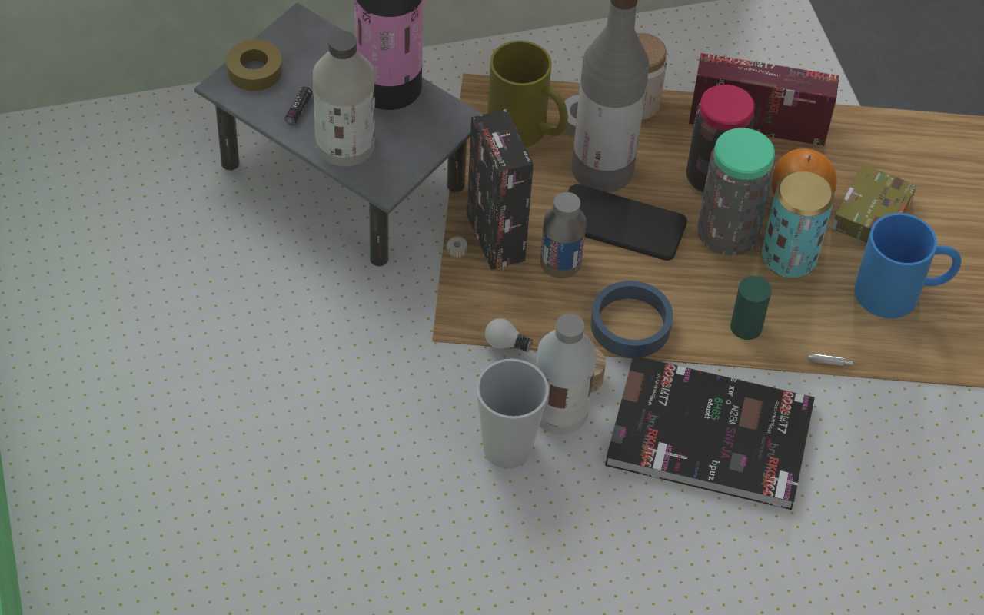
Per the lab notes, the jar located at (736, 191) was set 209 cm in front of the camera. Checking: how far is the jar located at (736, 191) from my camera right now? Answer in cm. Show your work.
Distance = 209.0 cm, as given
There's nothing to calculate: the depth is 209.0 cm.
